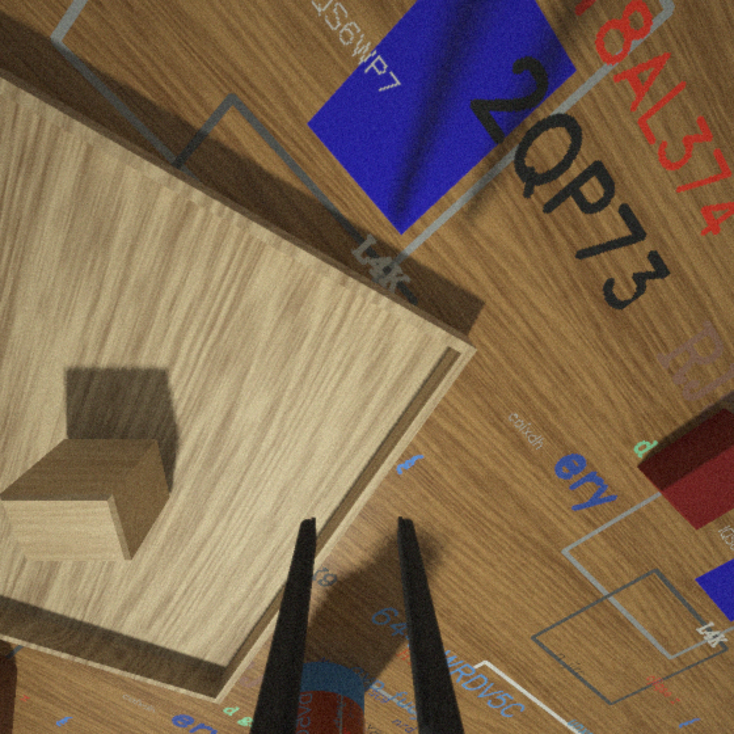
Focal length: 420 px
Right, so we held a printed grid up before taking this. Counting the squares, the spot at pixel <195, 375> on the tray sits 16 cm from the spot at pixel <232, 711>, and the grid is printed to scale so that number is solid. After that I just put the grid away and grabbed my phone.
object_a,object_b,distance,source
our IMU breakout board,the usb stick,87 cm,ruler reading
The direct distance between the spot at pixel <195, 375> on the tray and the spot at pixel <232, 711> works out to 16 cm.
